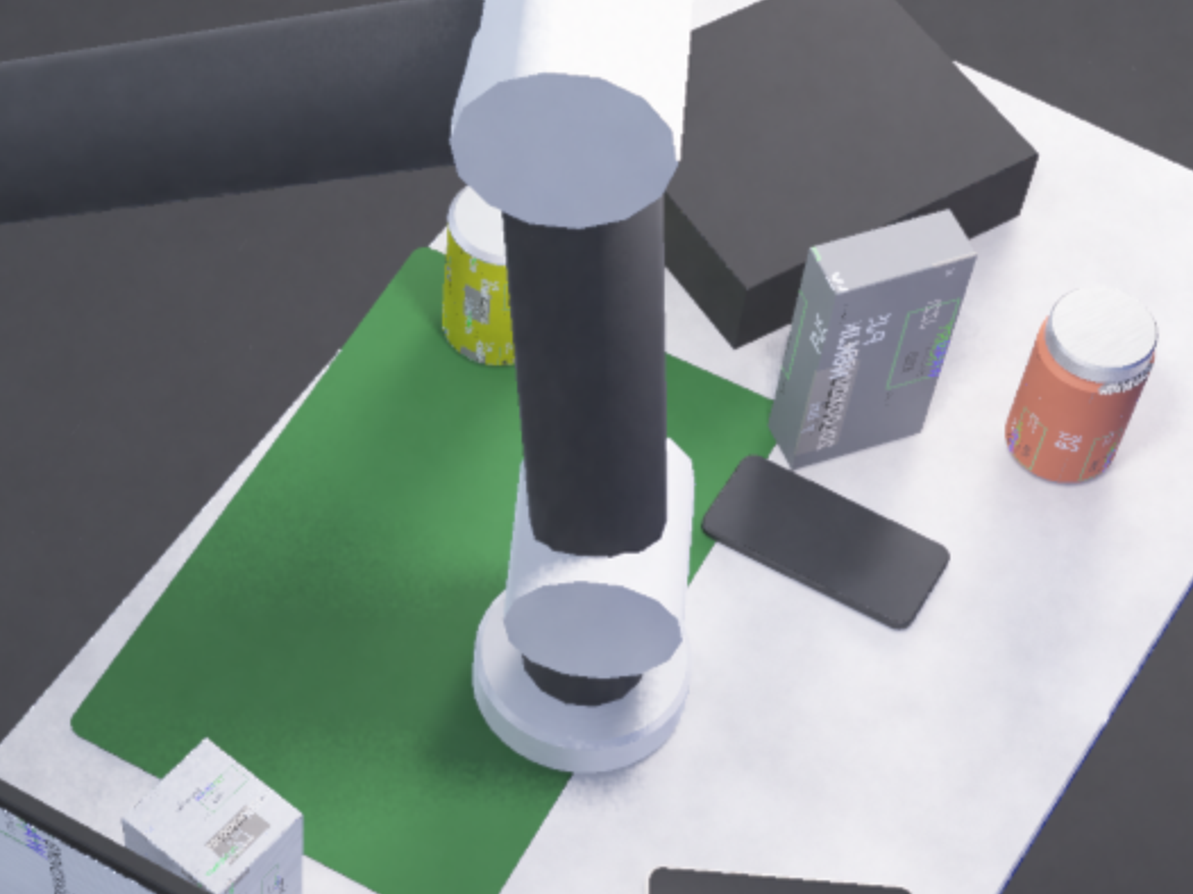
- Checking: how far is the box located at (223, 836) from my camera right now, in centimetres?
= 145
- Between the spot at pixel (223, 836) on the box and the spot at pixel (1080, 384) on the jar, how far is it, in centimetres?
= 61
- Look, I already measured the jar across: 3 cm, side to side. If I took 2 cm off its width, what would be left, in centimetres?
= 1
